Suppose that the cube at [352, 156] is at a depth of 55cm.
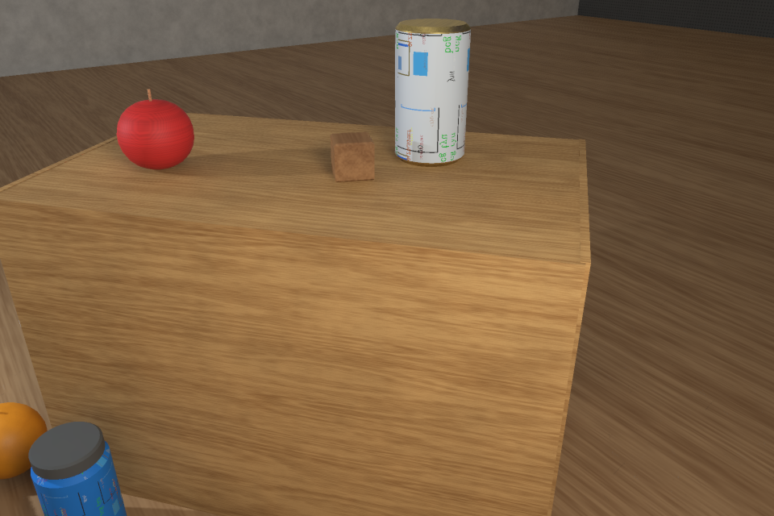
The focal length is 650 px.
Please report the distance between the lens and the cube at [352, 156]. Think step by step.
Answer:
Distance ≈ 55.0 cm (given)
There's nothing to calculate: the depth is 55.0 cm.
